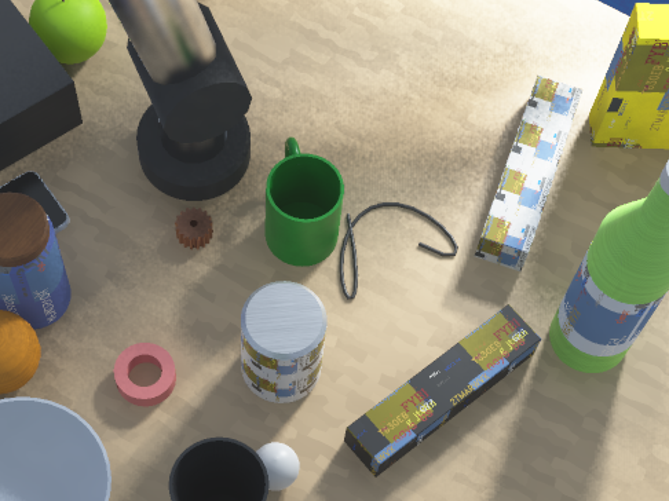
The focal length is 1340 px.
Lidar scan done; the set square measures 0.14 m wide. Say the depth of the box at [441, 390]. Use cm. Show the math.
Actual size: about 5.0 cm
Edge pixels: (425, 367), (459, 411)
Size in pixels = sqrt((459 - 425)^2 + (411 - 367)^2) = 56 px
Depth = focal length * actual size / size in pixels = 1340 * 5.0 / 56 = 119.6 cm
